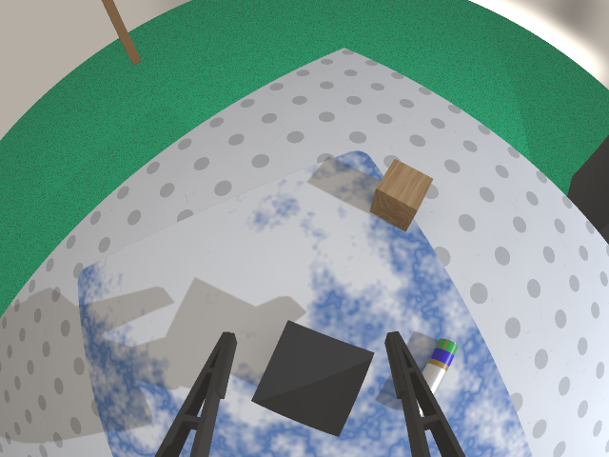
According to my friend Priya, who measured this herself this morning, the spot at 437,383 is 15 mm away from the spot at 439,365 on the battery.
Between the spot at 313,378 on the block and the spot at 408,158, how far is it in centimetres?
25.4 cm

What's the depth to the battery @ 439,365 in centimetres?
18.2 cm

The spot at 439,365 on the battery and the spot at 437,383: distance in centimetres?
1.5 cm

